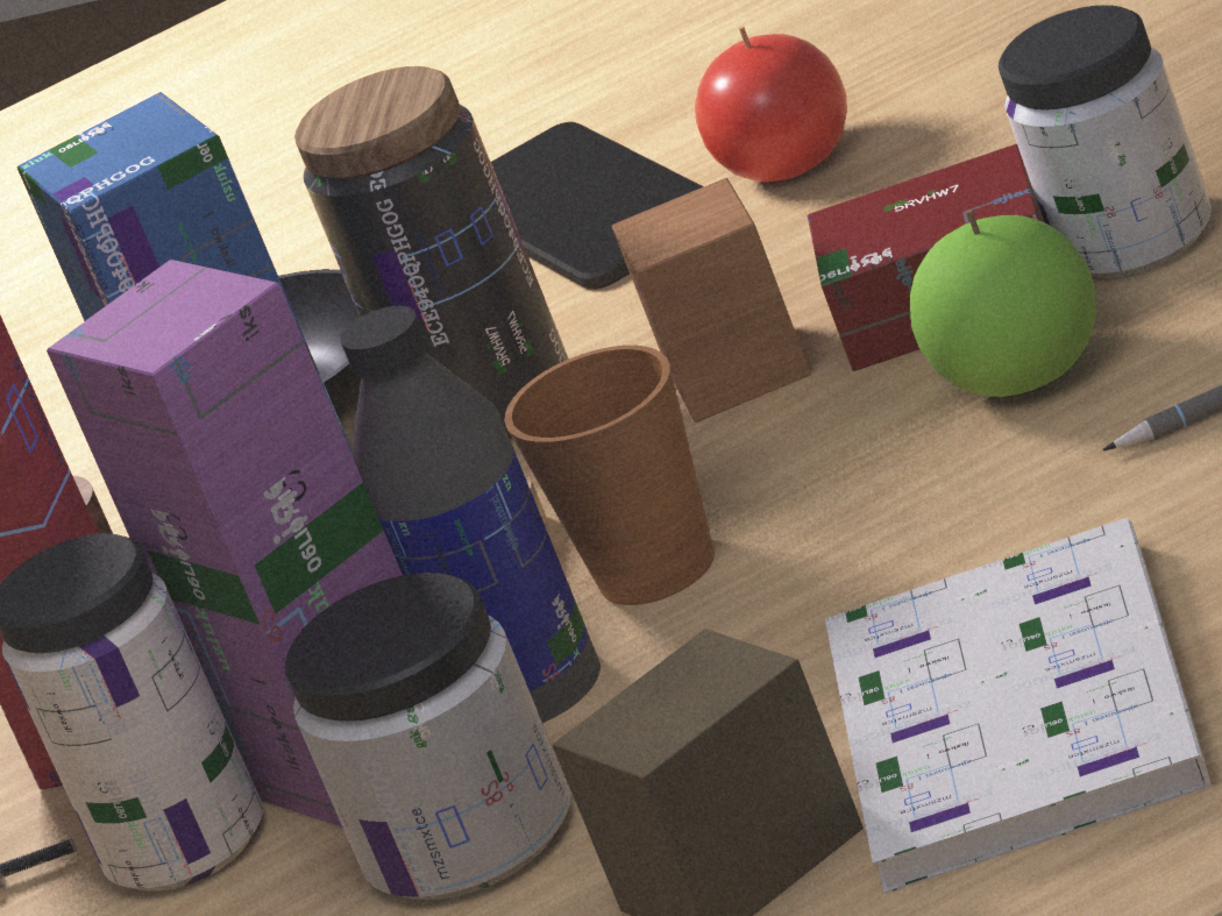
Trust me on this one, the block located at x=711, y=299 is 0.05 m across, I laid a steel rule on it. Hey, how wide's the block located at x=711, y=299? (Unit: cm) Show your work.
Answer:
Real span = 5.0 cm, as given
Answer: 5.0 cm
